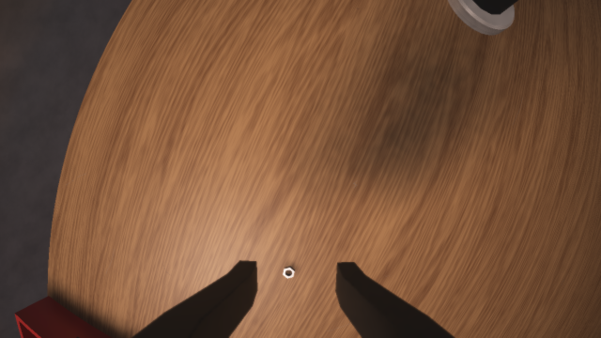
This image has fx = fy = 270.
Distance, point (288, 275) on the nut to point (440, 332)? Looks like 18.9cm.
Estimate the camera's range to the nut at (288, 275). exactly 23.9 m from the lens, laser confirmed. Roughly 23.9cm. The 23.9 m figure must have the wrong number or unit.
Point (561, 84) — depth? Approximately 22.7cm.
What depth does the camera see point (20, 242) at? Estimated at 32.2cm.
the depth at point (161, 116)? Close to 24.4cm.
